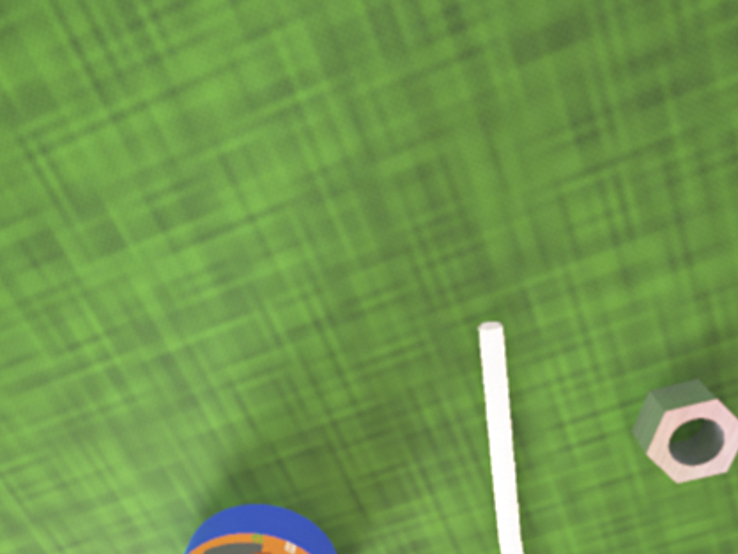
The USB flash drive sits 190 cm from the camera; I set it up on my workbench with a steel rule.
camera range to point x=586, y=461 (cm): 20.8
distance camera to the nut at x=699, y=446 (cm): 19.9
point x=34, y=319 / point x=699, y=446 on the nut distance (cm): 20.8
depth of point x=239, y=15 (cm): 17.4
